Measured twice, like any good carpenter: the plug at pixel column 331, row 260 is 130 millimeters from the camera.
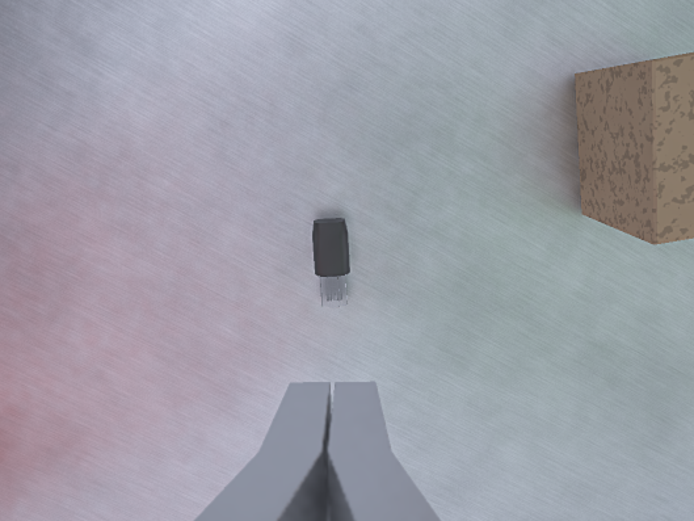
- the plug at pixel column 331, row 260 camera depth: 130 millimeters
